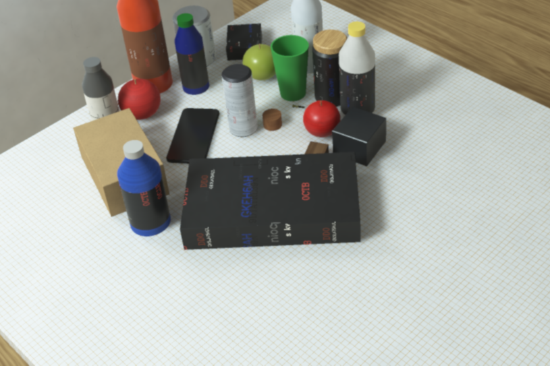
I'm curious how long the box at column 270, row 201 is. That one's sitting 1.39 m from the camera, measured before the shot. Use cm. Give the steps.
Distance from the camera = 139.0 cm, as given
Edge pixels: (184, 204), (358, 197)
Span in pixels = sqrt((358 - 184)^2 + (204 - 197)^2) = 174 px
Focal length: about 870 px
Physical span = distance from the camera * span in pixels / focal length = 139.0 * 174 / 870 = 27.8 cm
